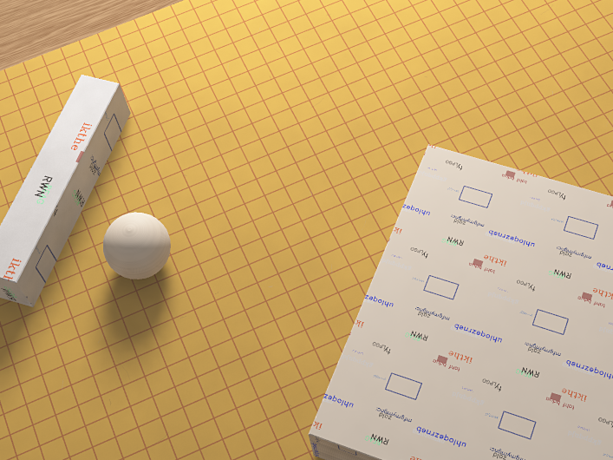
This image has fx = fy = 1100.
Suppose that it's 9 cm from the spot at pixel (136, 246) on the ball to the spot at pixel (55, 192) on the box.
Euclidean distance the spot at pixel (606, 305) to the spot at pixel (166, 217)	36 cm
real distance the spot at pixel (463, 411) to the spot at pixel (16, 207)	39 cm
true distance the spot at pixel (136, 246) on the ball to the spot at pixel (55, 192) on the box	9 cm
